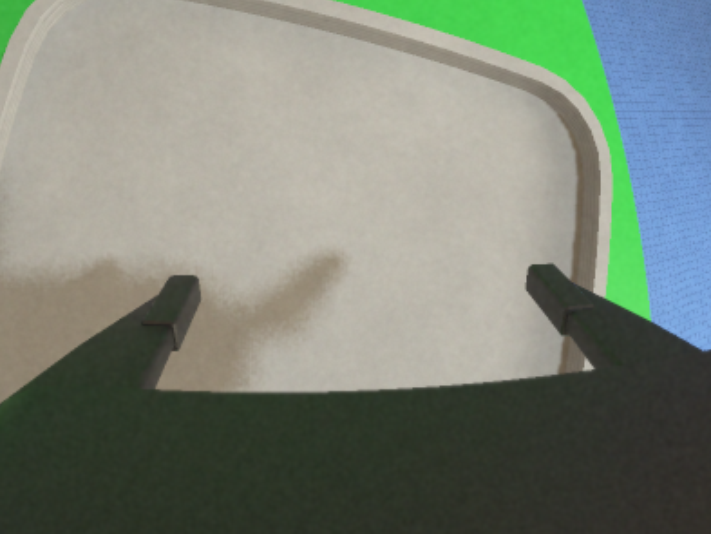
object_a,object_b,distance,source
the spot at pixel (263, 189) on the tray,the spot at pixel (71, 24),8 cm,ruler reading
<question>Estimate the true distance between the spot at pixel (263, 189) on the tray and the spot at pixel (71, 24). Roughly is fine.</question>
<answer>8 cm</answer>
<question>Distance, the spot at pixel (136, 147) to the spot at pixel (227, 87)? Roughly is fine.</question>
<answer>Approximately 3 cm</answer>
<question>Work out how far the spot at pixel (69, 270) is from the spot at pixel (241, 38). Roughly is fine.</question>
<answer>Approximately 9 cm</answer>
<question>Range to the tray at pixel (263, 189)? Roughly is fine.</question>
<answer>Approximately 14 cm</answer>
